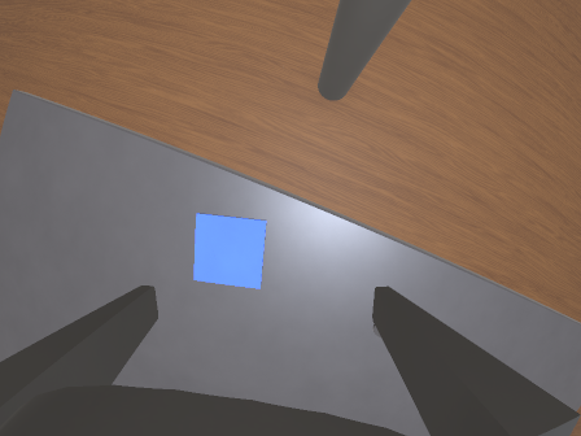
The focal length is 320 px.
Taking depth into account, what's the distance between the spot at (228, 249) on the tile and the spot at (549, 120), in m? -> The distance is about 1.218 meters.
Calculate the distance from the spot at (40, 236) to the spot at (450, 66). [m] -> approx 1.103 meters
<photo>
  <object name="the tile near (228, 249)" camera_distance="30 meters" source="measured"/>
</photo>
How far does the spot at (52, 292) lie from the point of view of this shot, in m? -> About 0.319 meters from the camera.
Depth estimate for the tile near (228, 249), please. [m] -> I think there's been a mix-up: it looks like 0.302 meters, not 30 meters.
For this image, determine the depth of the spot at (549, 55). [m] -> Close to 0.822 meters.
